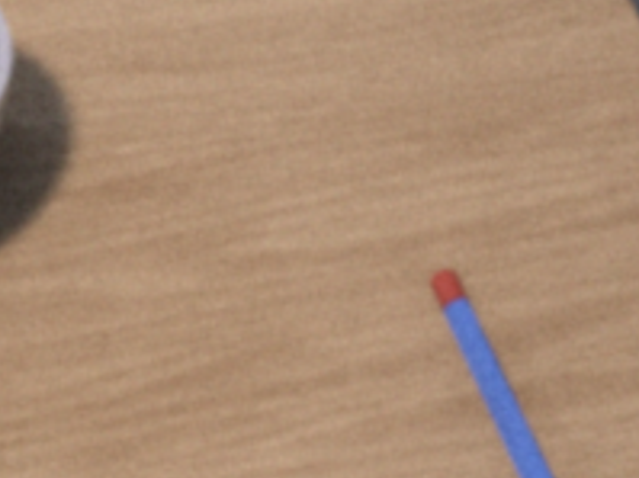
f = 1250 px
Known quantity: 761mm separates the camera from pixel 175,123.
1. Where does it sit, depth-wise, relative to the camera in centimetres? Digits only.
76.1
